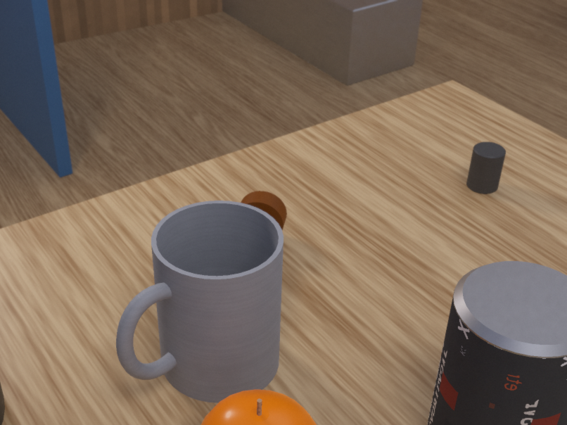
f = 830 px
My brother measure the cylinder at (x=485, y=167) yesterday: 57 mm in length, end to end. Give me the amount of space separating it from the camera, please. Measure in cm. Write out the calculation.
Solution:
True size = 5.7 cm (given)
Opposite edges: (481, 193), (491, 142)
Size in pixels = √((491 − 481)² + (193 − 142)²) = 52 px
Depth = focal length × true size ÷ size in pixels = 830 × 5.7 ÷ 52 = 91.0 cm
